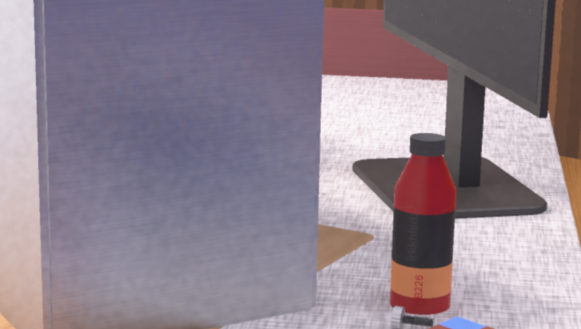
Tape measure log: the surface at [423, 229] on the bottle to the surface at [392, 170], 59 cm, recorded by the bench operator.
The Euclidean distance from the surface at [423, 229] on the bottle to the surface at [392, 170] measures 59 cm.
